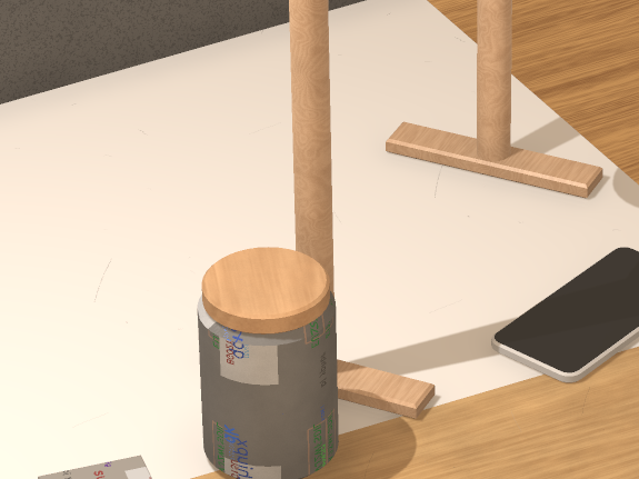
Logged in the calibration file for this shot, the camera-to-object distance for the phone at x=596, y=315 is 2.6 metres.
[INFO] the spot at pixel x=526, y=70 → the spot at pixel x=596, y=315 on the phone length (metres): 1.8
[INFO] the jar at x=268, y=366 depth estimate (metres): 2.4
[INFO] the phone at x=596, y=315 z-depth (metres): 2.6
